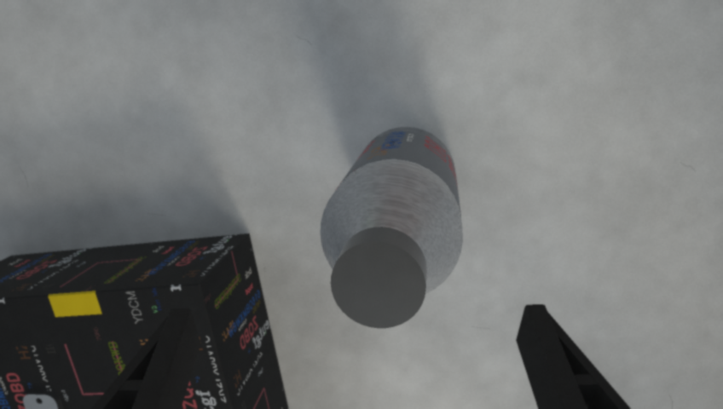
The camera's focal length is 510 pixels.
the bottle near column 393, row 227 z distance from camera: 6.7 inches.
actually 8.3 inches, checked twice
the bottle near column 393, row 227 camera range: 8.3 inches.
